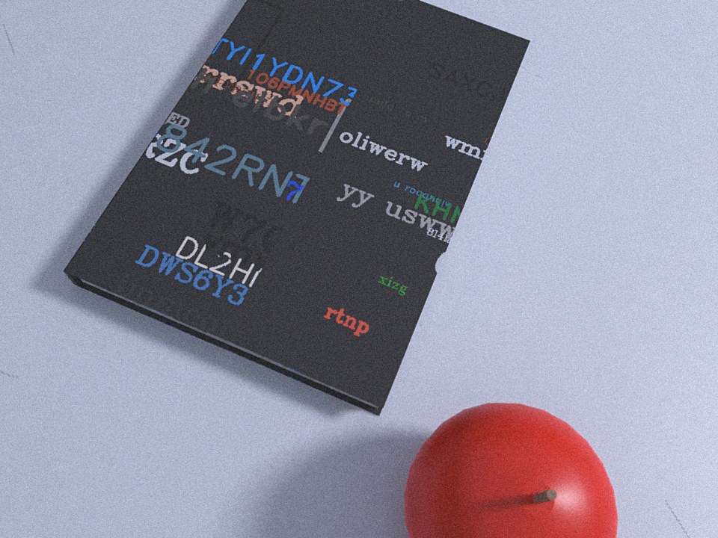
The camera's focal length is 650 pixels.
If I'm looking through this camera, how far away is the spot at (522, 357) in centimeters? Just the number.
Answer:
23.9
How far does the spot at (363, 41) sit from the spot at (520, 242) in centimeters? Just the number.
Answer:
10.8
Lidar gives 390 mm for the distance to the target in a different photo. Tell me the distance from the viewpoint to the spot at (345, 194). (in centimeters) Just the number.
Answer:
24.6
